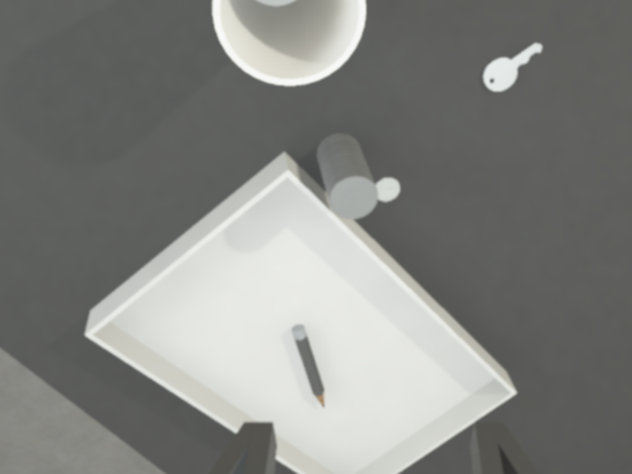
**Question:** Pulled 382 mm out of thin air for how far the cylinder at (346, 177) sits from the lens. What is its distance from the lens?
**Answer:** Around 434 mm.

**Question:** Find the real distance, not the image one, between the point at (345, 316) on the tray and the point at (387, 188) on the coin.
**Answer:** That's roughly 122 mm.

